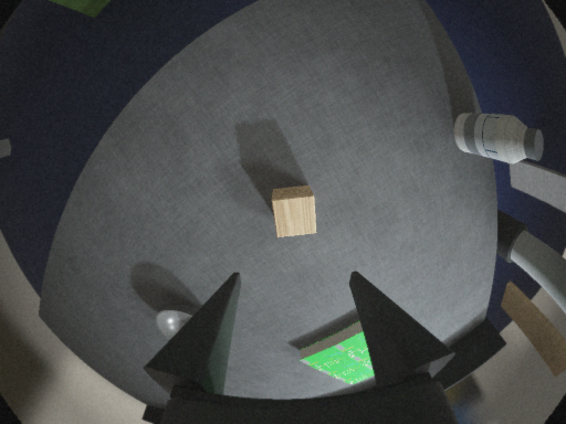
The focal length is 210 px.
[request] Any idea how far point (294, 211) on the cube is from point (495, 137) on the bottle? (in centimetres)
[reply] roughly 22.3 centimetres
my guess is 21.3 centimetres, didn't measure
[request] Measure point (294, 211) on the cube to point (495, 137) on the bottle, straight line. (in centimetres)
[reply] Approximately 22.3 centimetres.
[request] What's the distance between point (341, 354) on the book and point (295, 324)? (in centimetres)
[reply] They're about 11.1 centimetres apart.
